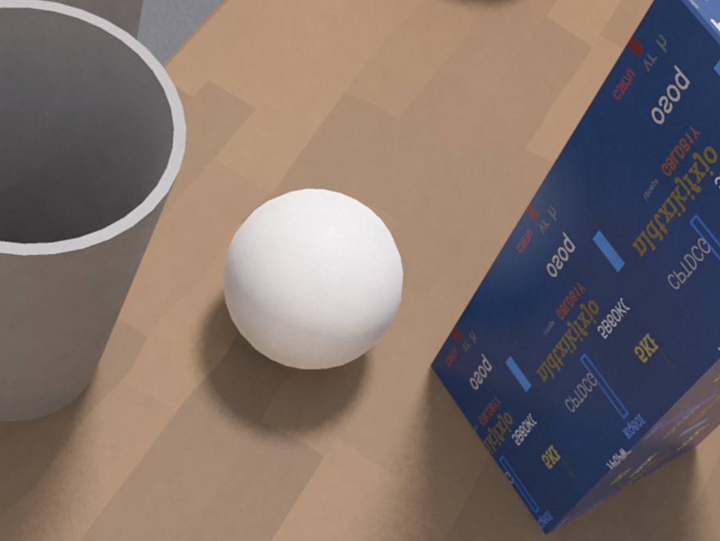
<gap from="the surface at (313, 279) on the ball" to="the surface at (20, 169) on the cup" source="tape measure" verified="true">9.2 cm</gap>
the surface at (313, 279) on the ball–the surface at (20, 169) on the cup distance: 9.2 cm
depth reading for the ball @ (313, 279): 40.2 cm
